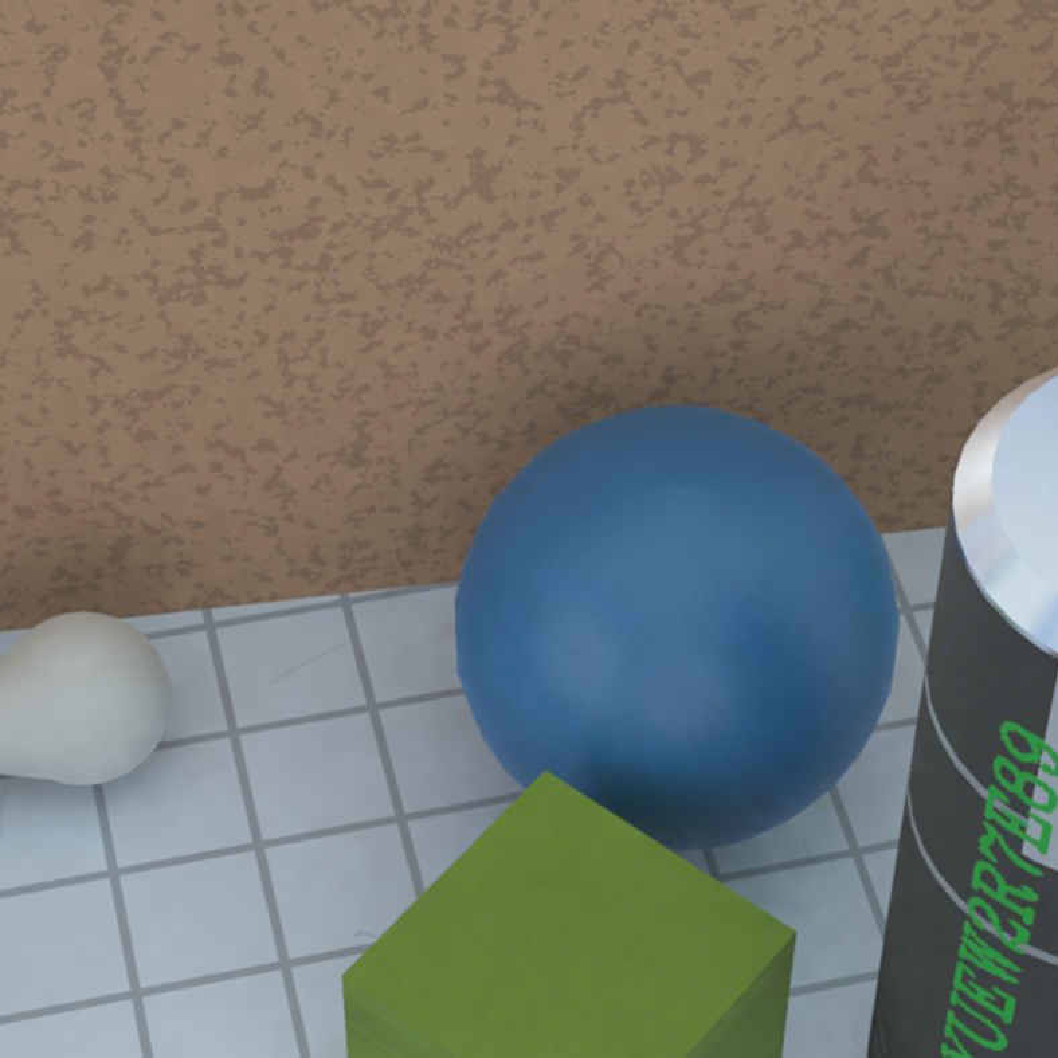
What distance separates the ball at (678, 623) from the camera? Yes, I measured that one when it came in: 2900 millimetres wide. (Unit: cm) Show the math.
2900 millimetres can't be right, so I'll go by the picture.
Real span ≈ 6.5 cm
Edge pixels: (474, 533), (883, 707)
Span in the image = √((883 − 474)² + (707 − 533)²) = 444 px
Focal length ≈ 3310 px
Depth = focal length × real span / span in the image = 3310 × 6.5 / 444 = 48.5 cm
